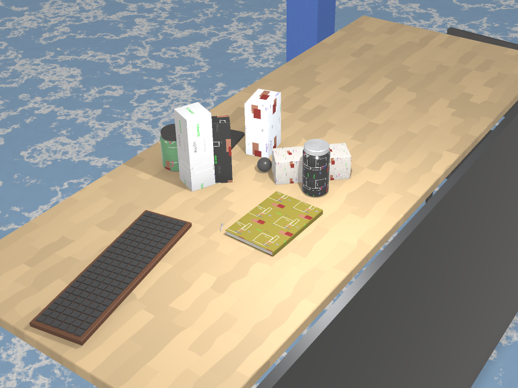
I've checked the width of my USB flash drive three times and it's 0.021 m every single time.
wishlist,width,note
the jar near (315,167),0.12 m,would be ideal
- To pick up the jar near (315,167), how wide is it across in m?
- ~0.07 m.
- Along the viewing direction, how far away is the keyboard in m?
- ~1.62 m.
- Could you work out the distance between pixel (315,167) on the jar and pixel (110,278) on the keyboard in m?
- ~0.57 m.
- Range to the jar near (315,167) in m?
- ~1.83 m.
